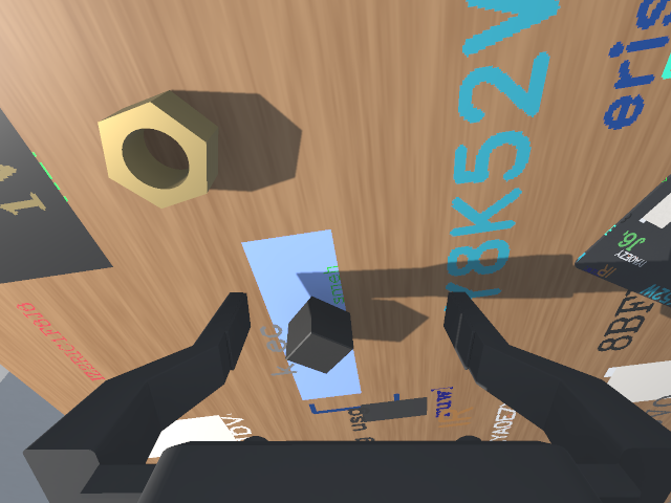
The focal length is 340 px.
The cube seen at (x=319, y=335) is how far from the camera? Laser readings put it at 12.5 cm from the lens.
12.5 cm

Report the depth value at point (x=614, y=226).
Approx. 12.4 cm

